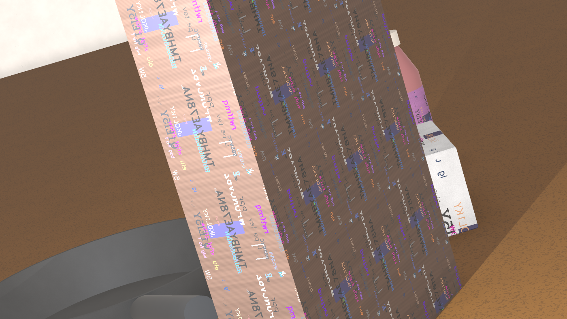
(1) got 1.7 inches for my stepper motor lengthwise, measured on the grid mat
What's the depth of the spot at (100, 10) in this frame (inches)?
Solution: 149.1 inches
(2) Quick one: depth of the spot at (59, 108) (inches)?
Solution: 106.2 inches
